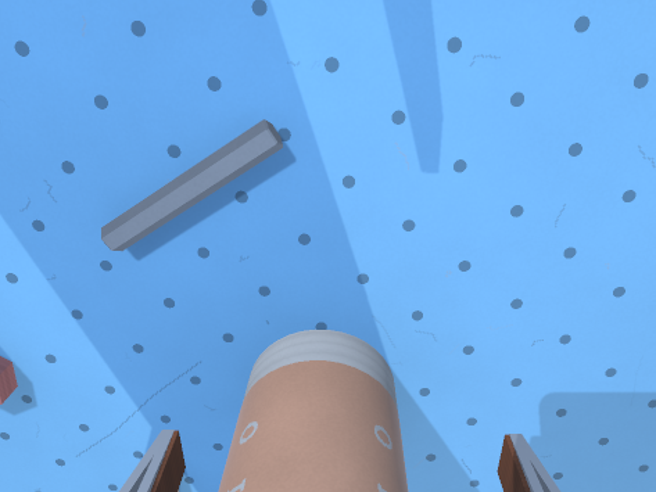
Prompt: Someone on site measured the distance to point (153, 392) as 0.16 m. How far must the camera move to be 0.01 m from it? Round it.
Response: 0.15 m

